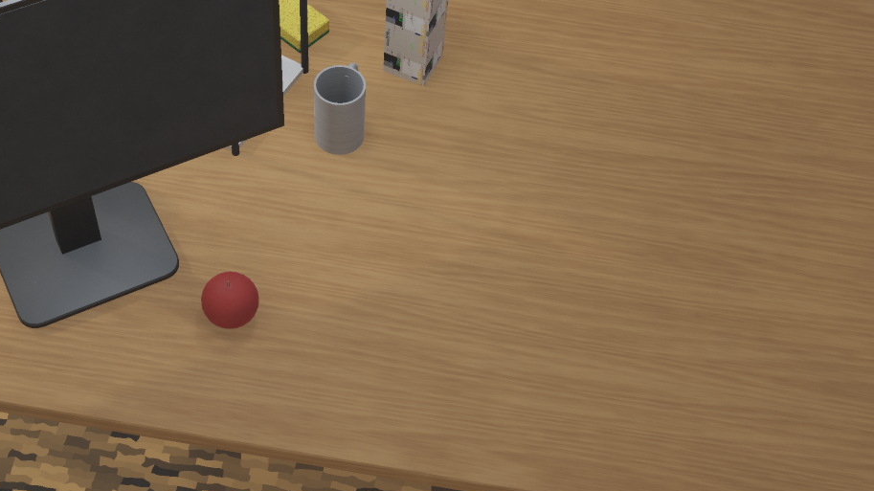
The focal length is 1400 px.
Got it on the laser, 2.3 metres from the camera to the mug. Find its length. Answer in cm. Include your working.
Distance from the camera ≈ 230.0 cm (your figure)
Endpoints: (339, 65), (339, 154)
Apparent size = 154 - 65 = 89 px
Real size = distance from the camera × apparent size / focal length = 230.0 × 89 / 1400 = 14.6 cm
